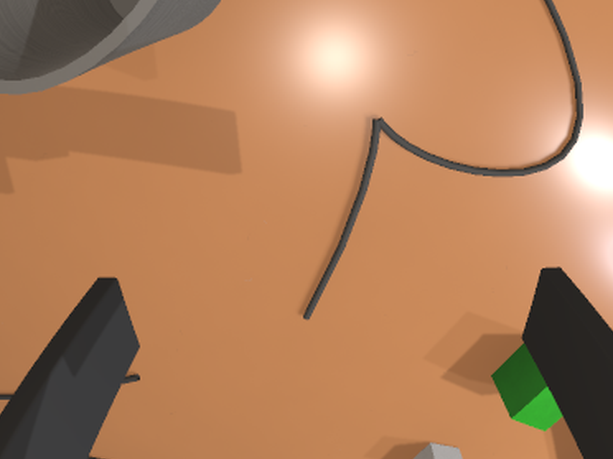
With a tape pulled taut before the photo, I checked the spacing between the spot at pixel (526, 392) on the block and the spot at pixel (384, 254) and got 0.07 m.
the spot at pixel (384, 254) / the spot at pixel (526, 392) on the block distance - 0.07 m
